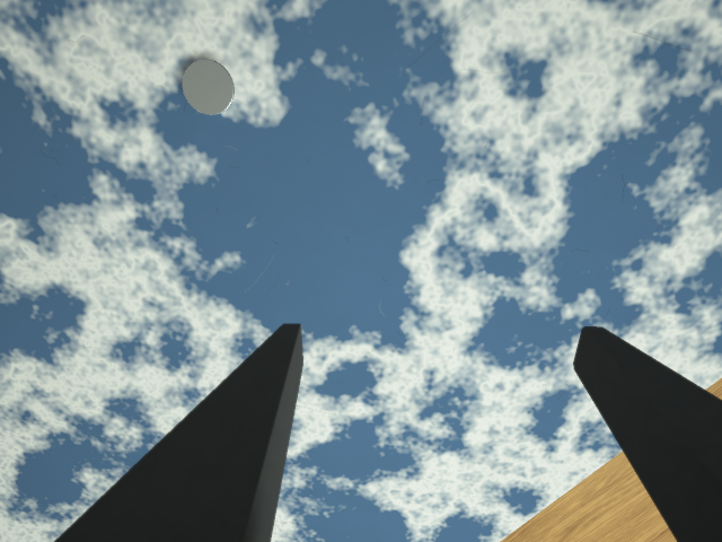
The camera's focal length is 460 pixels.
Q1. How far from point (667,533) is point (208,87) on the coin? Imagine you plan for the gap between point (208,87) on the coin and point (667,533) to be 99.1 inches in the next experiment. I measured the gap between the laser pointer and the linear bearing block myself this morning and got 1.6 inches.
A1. As the crow flies, point (208,87) on the coin to point (667,533) is 79.1 inches.

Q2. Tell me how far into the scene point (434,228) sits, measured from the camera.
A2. The camera is separated from point (434,228) by 10.1 inches.

